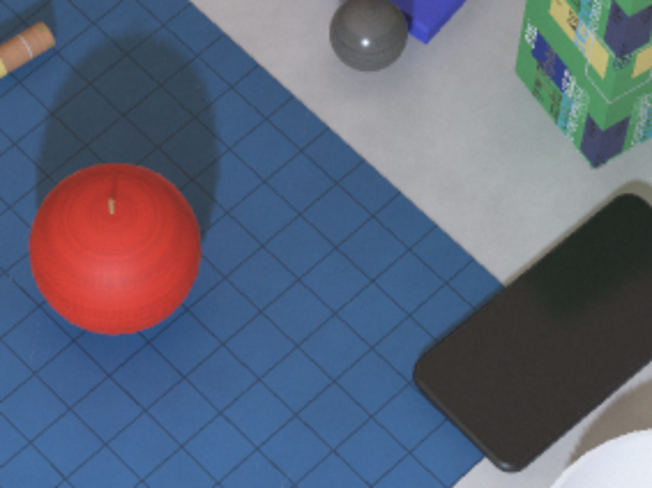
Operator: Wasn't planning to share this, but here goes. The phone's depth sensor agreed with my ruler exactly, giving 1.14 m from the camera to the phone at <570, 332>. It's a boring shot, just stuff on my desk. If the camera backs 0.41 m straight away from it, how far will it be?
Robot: 1.55 m
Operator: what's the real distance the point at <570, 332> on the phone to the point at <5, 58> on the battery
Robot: 0.26 m
